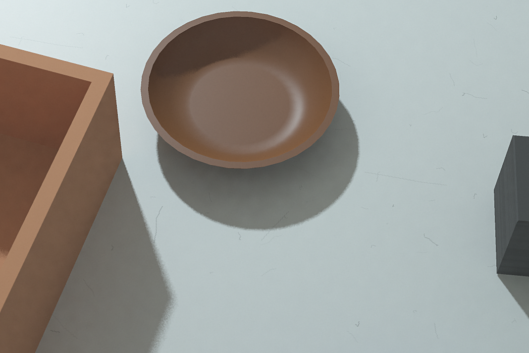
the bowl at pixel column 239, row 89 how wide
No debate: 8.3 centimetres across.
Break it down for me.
Real span = 8.3 cm, as given
Answer: 8.3 cm
